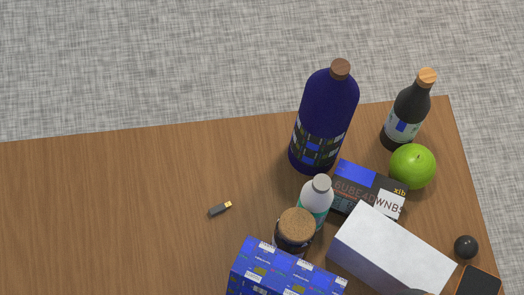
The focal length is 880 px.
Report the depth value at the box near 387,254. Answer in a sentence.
In camera coordinates, the box near 387,254 has a depth of 1.42 m.
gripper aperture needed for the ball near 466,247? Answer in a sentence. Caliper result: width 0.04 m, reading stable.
The ball near 466,247 has a width of 0.04 m.
